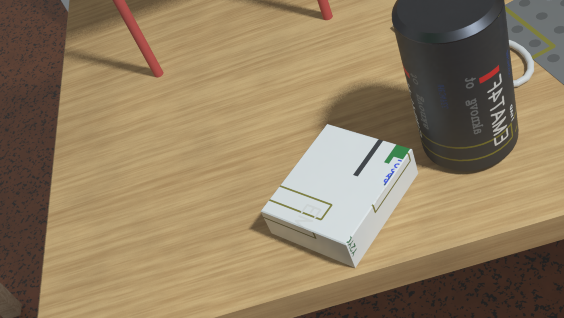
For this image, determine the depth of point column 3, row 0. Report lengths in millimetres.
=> 2878 mm
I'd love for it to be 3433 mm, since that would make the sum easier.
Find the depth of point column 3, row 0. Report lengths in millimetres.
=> 2878 mm
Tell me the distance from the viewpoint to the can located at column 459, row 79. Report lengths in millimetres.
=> 461 mm
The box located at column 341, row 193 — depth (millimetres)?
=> 511 mm
